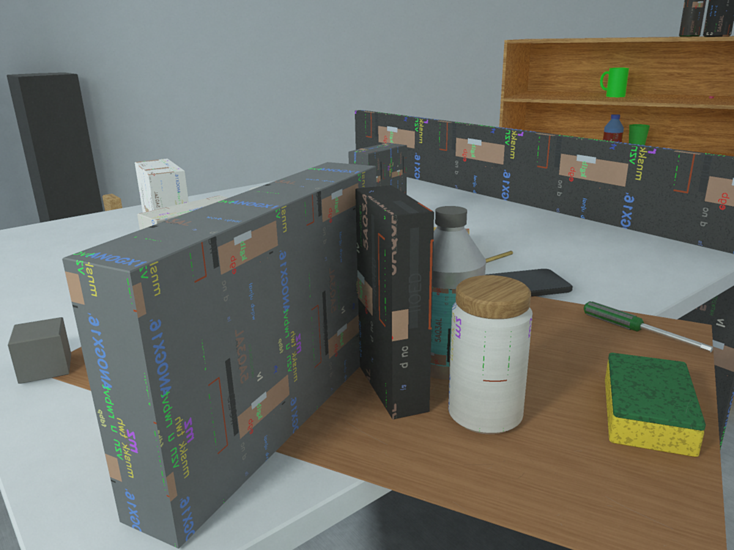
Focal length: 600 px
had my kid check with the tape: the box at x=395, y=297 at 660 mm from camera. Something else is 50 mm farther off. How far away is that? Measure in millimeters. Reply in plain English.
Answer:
That would be 710 mm.
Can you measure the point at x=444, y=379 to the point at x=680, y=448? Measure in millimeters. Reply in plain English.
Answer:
It comes to 284 mm.
